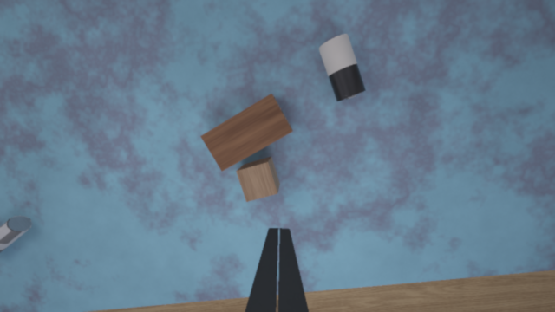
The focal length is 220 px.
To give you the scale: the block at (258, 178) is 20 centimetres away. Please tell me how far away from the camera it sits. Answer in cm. 20 centimetres
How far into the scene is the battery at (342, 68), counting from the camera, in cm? ~18.4 centimetres
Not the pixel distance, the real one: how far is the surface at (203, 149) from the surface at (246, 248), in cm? ~12 centimetres
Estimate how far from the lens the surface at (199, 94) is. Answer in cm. ~22.2 centimetres
